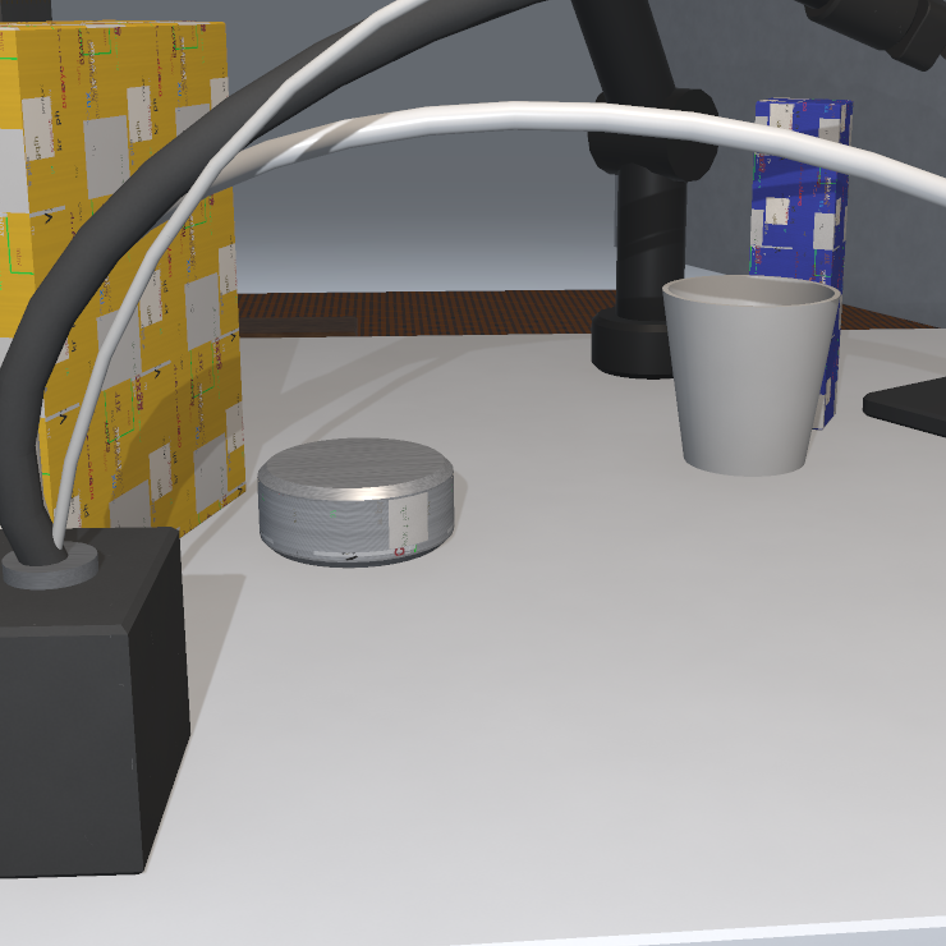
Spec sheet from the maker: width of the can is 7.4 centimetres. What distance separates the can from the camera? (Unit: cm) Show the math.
Real span = 7.4 cm, as given
Edge pixels: (258, 502), (453, 502)
Apparent span = 453 - 258 = 195 px
Focal length ~ 1560 px
Depth = focal length * real span / apparent span = 1560 * 7.4 / 195 = 59.2 cm
